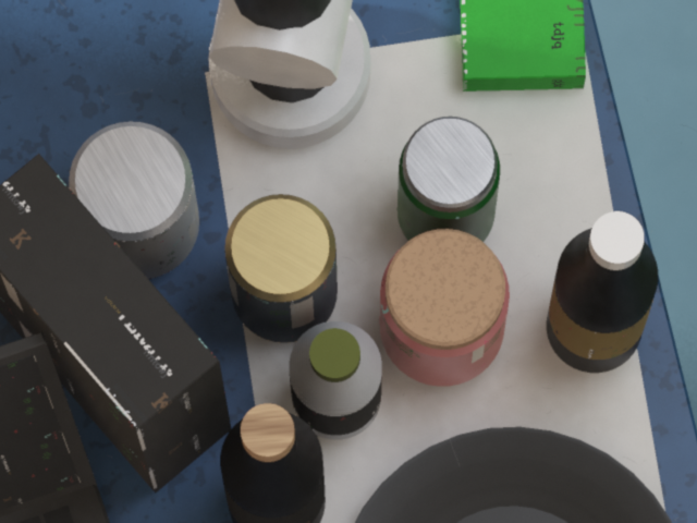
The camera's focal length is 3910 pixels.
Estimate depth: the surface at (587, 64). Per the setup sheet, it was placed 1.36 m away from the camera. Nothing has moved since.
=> 1.36 m
